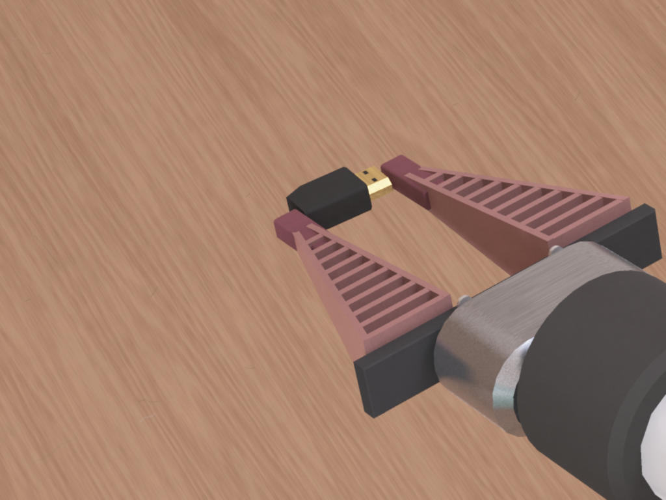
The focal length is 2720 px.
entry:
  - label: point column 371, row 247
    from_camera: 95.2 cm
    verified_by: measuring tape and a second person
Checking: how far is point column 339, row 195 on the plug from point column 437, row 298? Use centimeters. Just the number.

6.3

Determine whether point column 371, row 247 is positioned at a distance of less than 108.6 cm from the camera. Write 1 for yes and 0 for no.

1

